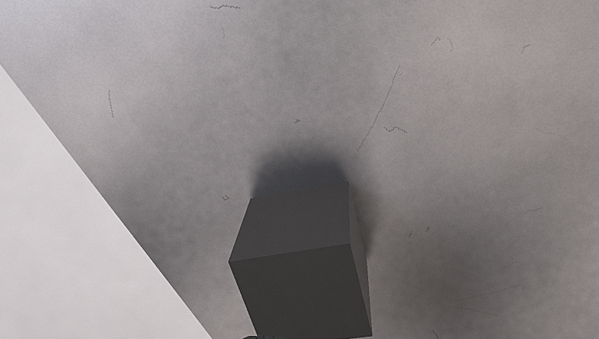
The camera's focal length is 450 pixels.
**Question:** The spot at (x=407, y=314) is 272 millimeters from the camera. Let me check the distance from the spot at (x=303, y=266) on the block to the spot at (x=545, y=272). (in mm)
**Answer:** It comes to 146 mm.

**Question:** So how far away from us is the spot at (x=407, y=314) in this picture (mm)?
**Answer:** It's 272 mm away.

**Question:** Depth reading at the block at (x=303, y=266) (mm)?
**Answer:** The camera is 194 mm from the block at (x=303, y=266).

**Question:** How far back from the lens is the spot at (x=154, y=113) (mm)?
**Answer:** The depth is 226 mm.

